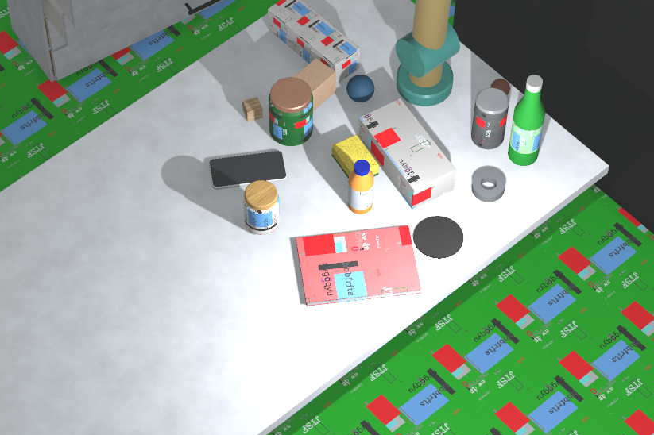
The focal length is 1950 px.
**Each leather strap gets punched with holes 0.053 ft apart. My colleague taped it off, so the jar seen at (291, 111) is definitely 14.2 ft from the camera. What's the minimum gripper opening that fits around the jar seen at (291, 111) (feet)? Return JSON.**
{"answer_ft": 0.3}

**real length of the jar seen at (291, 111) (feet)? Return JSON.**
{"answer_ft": 0.5}

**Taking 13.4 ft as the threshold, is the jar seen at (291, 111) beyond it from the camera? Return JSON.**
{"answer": true}

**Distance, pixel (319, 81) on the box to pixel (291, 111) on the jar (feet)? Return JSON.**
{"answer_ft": 0.5}

